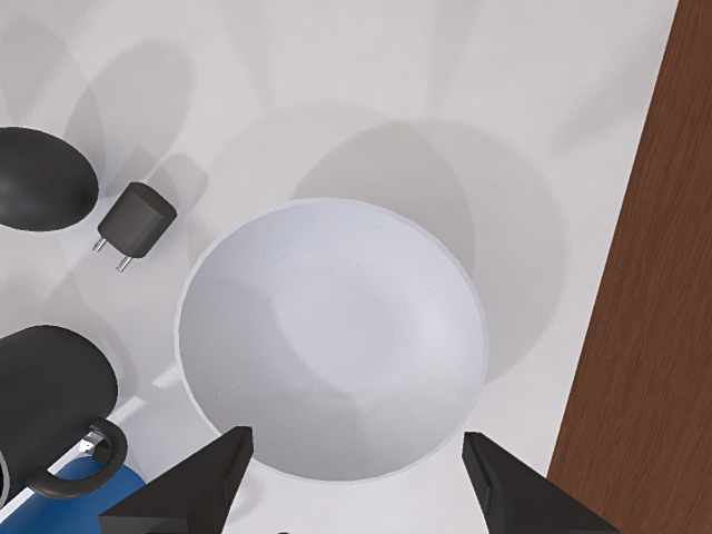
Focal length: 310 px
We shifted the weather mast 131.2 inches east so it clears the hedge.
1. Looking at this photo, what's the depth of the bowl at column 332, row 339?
about 8.6 inches
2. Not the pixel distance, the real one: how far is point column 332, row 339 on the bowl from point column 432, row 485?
about 5.9 inches
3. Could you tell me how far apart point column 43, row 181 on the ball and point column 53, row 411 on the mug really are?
about 5.5 inches
